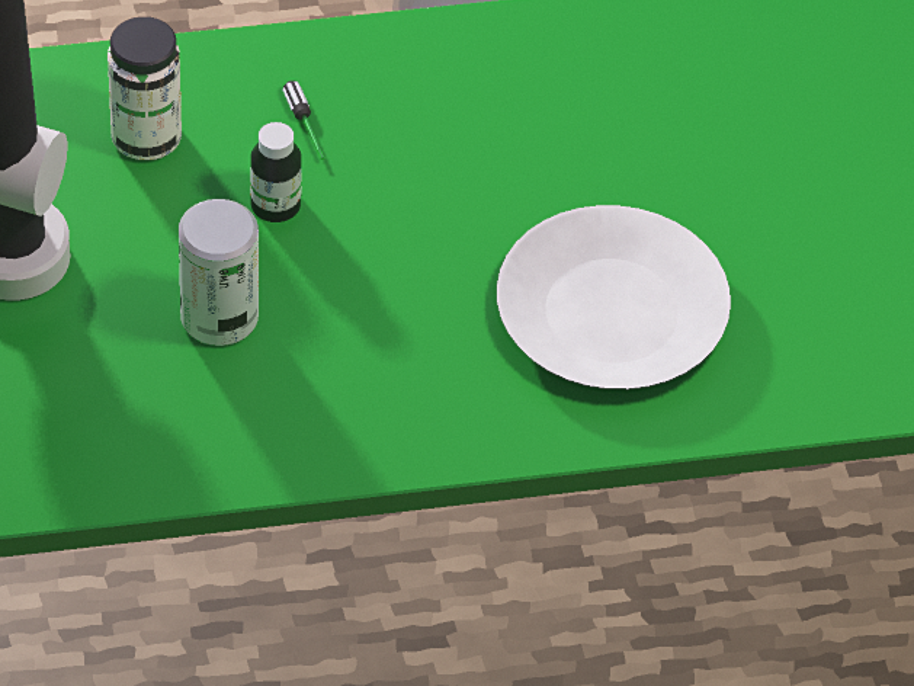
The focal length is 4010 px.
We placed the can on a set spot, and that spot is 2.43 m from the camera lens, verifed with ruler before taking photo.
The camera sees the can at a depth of 2.43 m.
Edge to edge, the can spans 0.05 m.
